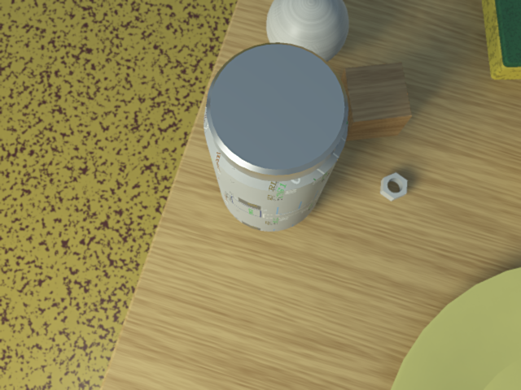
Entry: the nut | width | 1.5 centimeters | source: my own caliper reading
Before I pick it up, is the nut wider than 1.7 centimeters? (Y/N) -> N
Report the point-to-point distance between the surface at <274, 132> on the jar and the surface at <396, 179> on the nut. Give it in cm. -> 12.5 centimeters
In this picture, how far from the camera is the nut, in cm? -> 28.6 centimeters
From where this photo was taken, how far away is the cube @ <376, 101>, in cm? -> 26.9 centimeters
